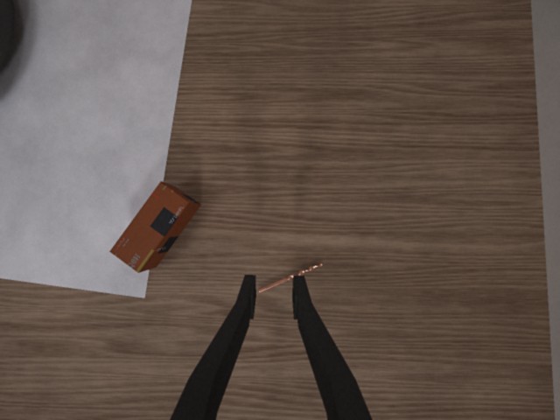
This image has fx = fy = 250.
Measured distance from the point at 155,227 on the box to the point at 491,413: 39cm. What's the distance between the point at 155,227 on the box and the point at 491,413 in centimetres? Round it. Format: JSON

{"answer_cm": 39}

